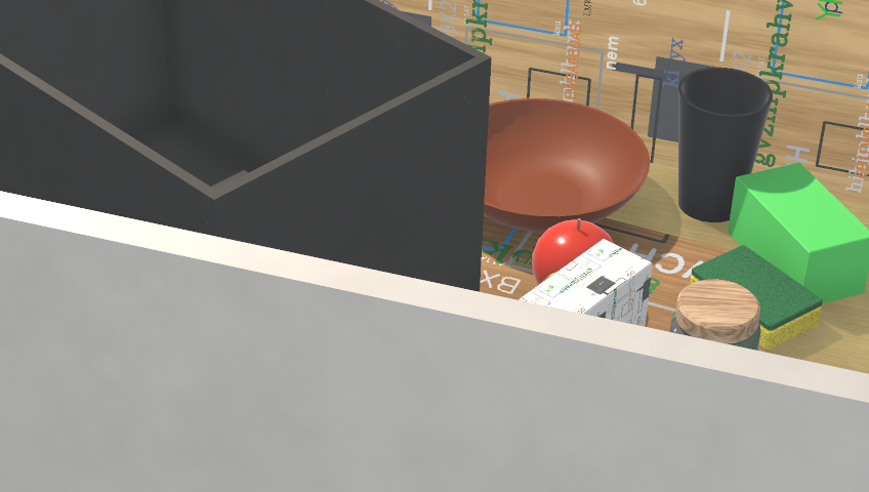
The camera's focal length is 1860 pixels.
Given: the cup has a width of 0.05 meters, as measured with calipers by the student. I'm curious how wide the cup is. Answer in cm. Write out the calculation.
Real size ≈ 5.0 cm, as given
Answer: 5.0 cm
